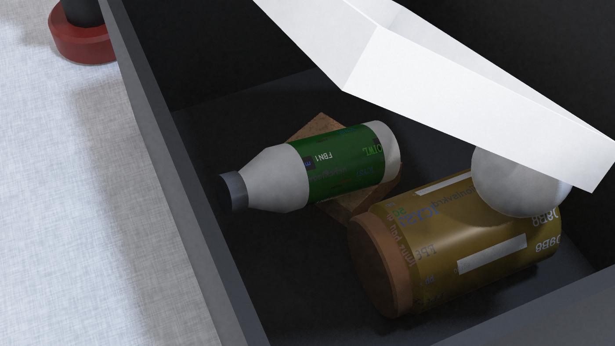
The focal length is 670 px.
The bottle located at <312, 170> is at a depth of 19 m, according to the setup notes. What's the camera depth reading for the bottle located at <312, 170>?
Roughly 19 in. The 19 m figure must have the wrong number or unit.
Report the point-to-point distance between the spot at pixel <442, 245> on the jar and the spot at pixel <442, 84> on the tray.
7 in.
